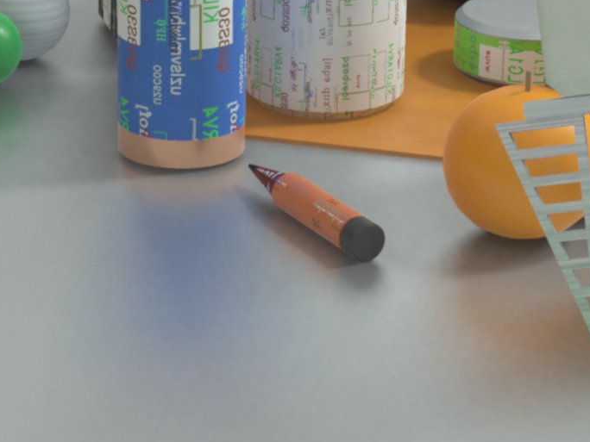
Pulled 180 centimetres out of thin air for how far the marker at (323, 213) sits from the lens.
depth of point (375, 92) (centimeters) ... 136
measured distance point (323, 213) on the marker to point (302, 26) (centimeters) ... 17
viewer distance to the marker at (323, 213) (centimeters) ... 120
